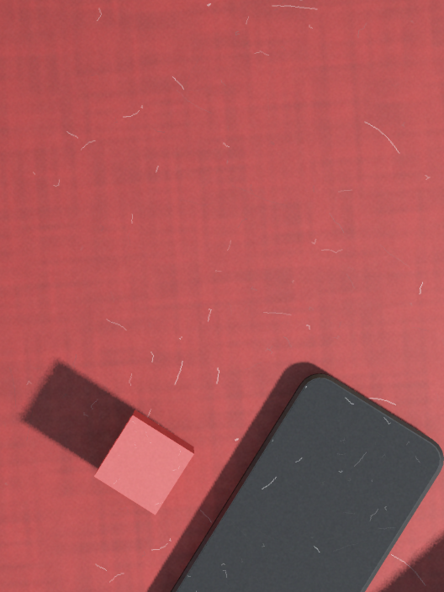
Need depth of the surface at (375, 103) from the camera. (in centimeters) 73.7 cm
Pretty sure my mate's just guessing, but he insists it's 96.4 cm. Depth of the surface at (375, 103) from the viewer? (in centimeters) 73.7 cm
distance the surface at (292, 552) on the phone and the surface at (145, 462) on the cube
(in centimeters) 7.6 cm
